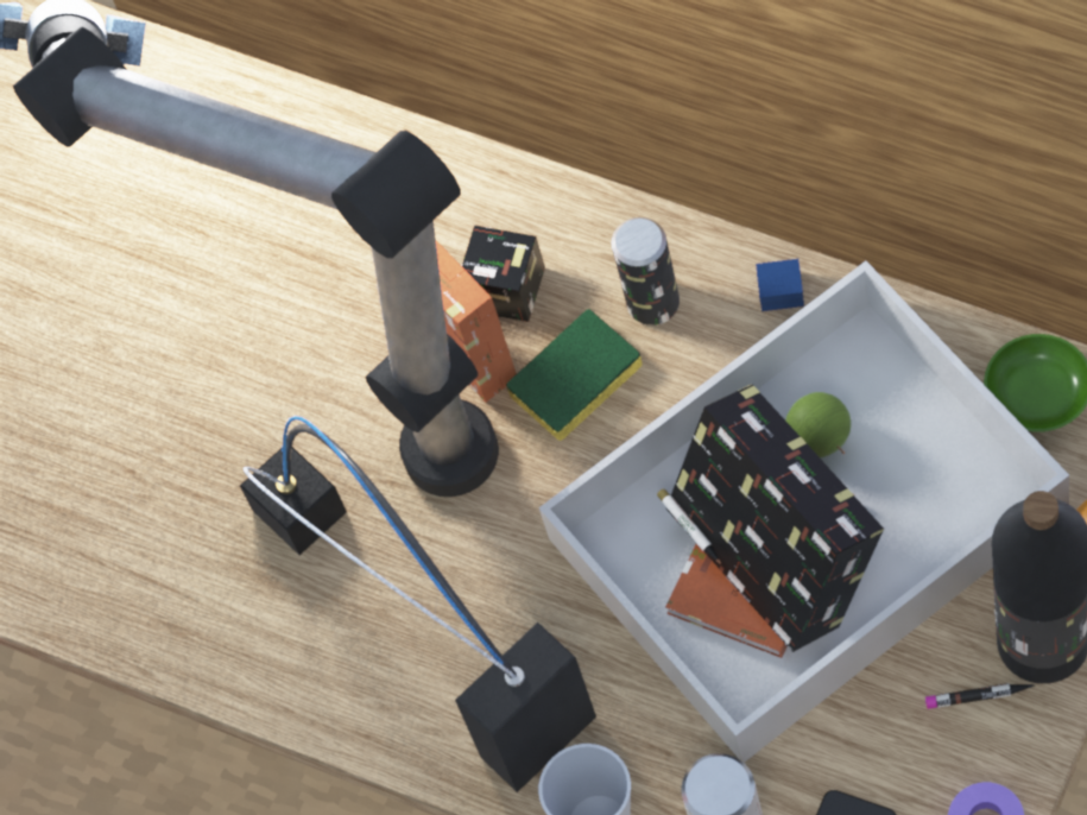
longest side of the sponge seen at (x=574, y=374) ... 0.12 m.
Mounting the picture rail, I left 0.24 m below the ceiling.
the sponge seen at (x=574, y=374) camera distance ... 3.46 m.
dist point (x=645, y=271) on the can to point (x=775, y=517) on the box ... 0.3 m.
